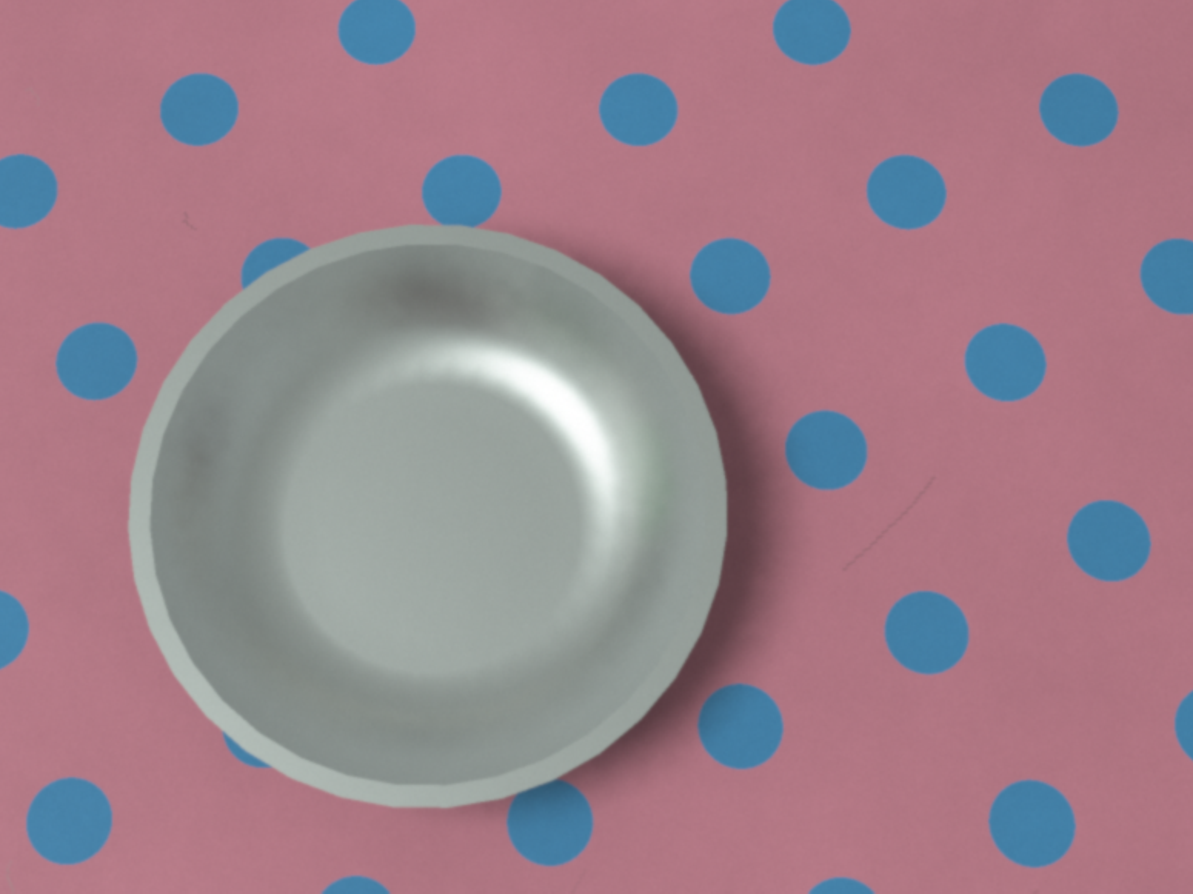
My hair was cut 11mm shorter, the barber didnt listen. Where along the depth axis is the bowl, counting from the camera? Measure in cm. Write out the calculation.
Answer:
Physical size: about 8.3 cm
Endpoints: (130, 516), (725, 516)
Apparent size = 725 - 130 = 595 px
Focal length: about 2420 px
Depth = focal length * physical size / apparent size = 2420 * 8.3 / 595 = 33.8 cm
